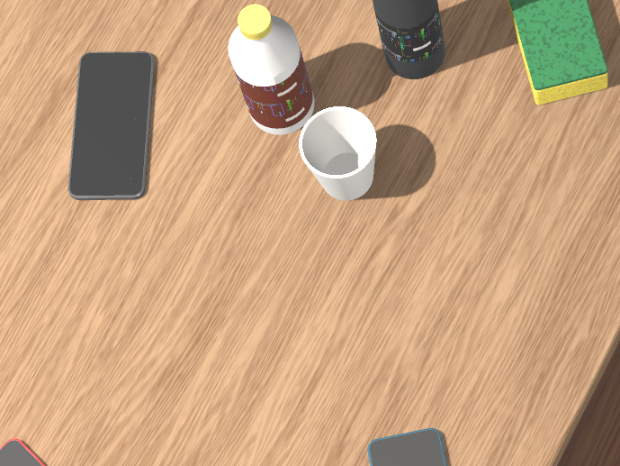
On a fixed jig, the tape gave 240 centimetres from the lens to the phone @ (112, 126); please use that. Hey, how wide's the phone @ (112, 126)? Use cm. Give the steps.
Depth: about 240.0 cm (as stated)
Opposite edges: (73, 122), (150, 128)
Apparent size = sqrt((150 - 73)^2 + (128 - 122)^2) = 77 px
Focal length: about 2460 px
Real size = depth * apparent size / focal length = 240.0 * 77 / 2460 = 7.5 cm
